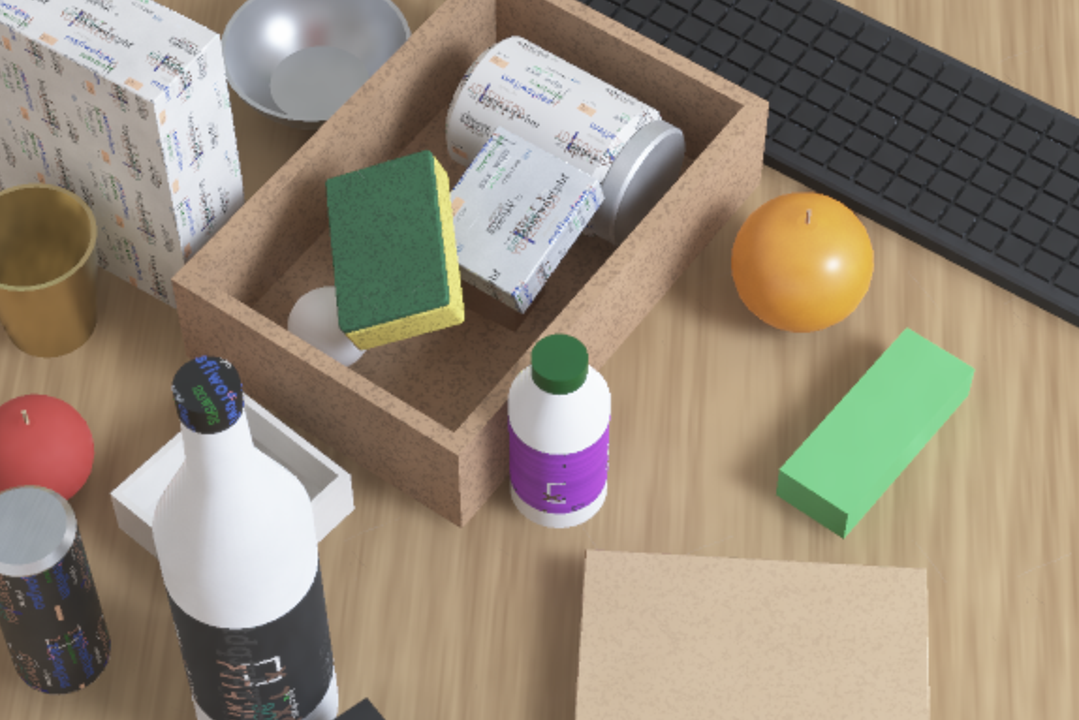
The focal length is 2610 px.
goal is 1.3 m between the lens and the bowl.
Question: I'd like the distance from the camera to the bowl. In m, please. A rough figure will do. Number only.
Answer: 1.6

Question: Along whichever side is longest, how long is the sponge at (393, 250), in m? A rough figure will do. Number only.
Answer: 0.1

